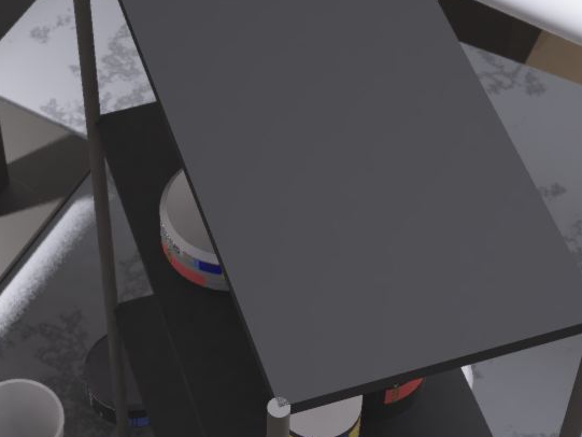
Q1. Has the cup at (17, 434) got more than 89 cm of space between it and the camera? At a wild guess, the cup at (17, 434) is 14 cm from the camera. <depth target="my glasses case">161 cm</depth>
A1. yes

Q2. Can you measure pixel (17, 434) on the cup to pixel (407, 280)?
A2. 73 cm

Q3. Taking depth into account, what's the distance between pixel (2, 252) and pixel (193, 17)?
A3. 75 cm

